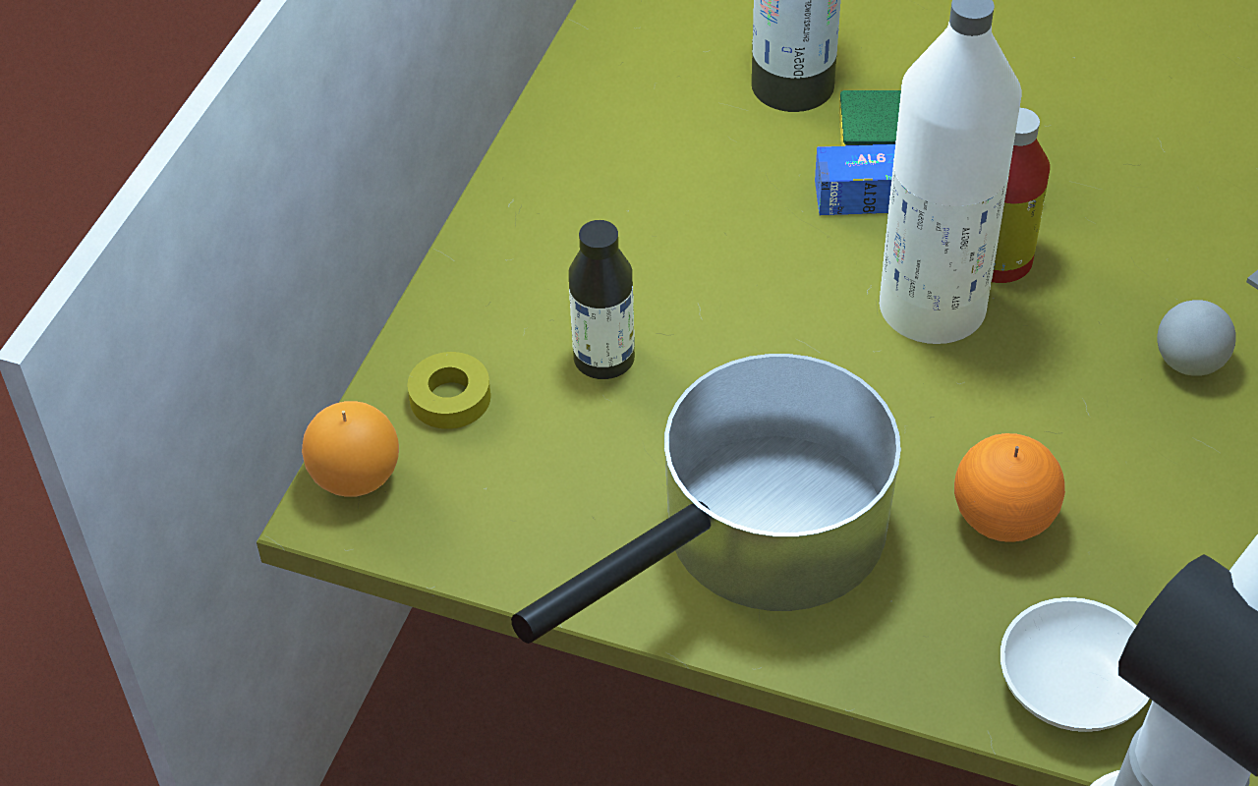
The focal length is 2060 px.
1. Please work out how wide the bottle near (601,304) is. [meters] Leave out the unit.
0.05
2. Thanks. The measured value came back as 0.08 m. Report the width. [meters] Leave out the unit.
0.08
